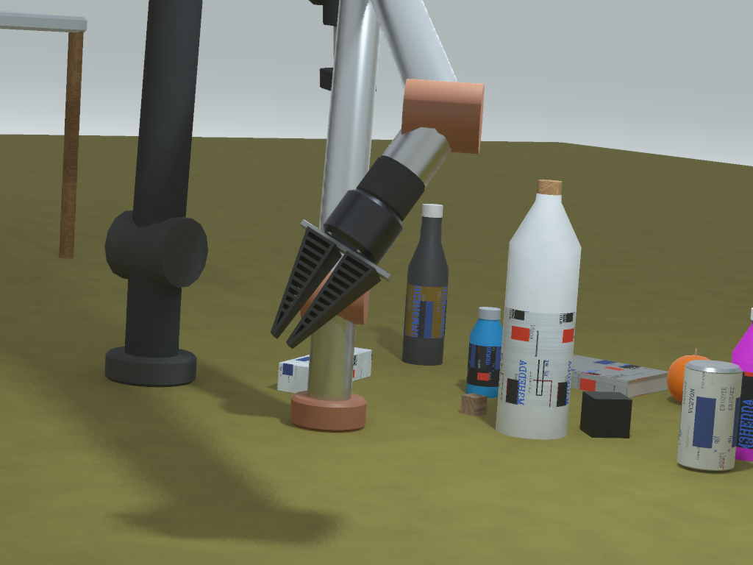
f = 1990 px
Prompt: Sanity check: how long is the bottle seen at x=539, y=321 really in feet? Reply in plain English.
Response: The longest visible dimension of the bottle seen at x=539, y=321 is 1 foot.

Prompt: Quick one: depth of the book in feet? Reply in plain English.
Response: Relative to the camera, the book sits at a depth of 9 feet.

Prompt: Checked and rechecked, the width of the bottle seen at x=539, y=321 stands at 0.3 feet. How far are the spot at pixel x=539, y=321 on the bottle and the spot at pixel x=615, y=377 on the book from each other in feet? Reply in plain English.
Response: The segment joining the spot at pixel x=539, y=321 on the bottle and the spot at pixel x=615, y=377 on the book has a length of 1.3 feet.

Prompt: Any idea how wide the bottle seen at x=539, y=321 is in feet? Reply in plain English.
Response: Measured across, the bottle seen at x=539, y=321 comes to 0.3 feet.

